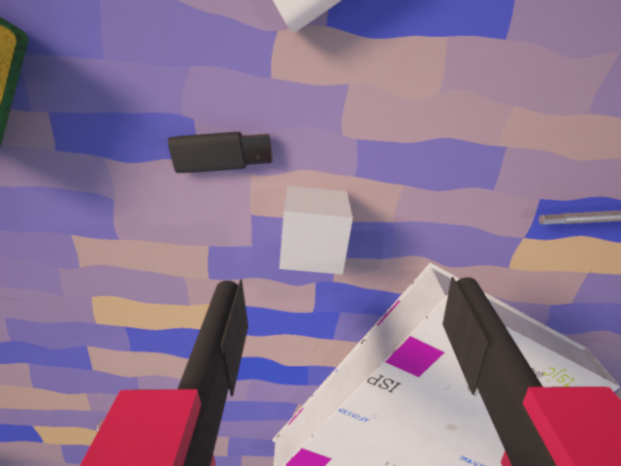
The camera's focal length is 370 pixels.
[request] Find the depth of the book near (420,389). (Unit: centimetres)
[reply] 20cm.
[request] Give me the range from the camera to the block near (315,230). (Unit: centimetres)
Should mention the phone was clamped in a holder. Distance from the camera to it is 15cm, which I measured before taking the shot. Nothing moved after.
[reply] That's given as 15cm.
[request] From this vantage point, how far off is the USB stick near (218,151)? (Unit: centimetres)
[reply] 16cm.
